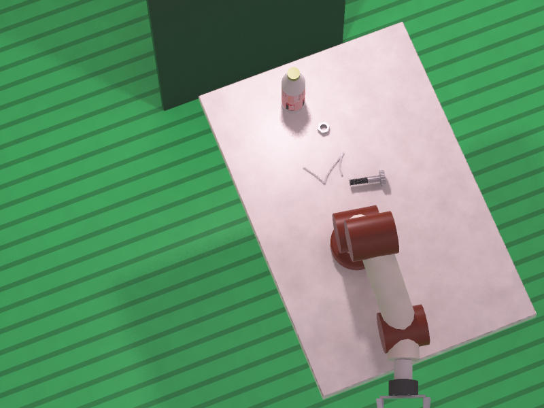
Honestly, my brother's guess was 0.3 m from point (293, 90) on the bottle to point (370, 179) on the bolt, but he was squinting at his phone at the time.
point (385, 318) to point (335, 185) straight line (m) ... 0.43
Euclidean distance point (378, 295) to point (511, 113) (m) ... 1.49
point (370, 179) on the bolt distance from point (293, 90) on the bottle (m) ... 0.28
